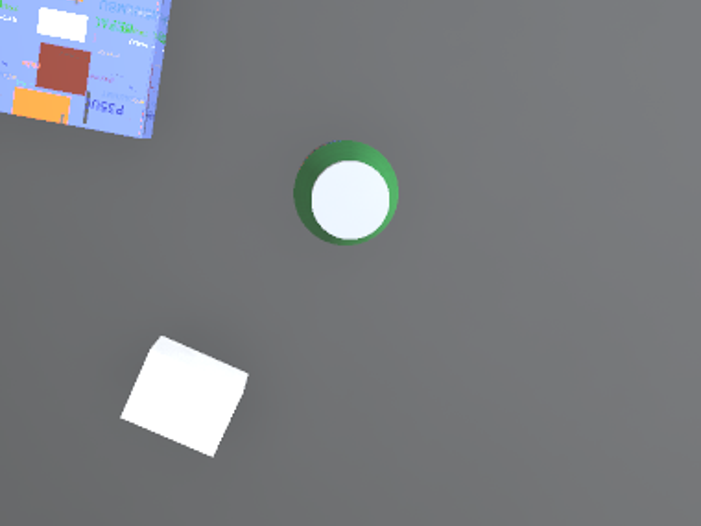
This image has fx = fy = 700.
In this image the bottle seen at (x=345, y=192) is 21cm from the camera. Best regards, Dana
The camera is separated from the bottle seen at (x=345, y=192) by 21cm.
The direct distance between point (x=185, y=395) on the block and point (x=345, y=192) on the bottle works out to 13cm.
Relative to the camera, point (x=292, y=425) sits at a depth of 32cm.
